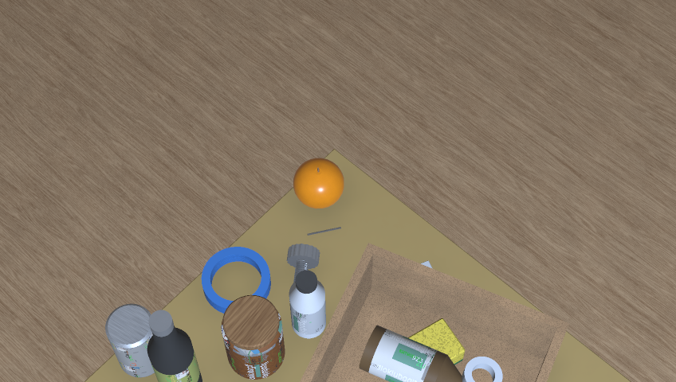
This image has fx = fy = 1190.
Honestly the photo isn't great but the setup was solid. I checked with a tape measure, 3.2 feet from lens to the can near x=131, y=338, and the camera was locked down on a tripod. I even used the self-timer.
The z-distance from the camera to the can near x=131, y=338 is 3.2 feet.
